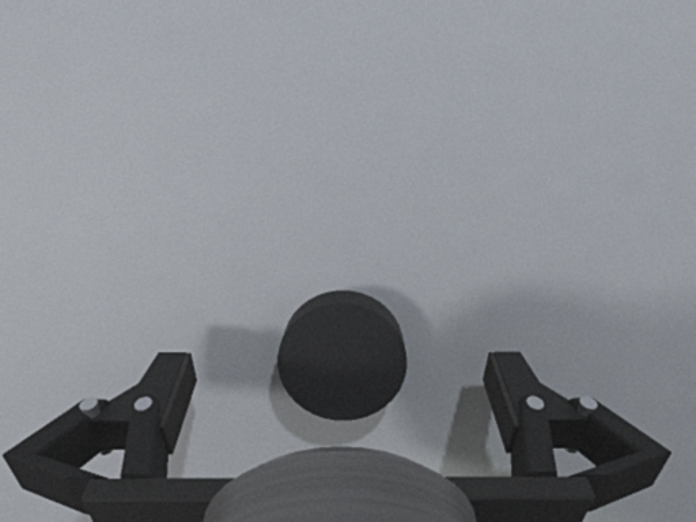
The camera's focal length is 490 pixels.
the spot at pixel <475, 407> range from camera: 18.1 cm
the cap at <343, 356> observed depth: 16.3 cm
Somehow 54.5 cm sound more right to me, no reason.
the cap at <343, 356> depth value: 16.3 cm
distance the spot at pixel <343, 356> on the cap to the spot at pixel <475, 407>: 5.6 cm
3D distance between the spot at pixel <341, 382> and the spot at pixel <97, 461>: 10.5 cm
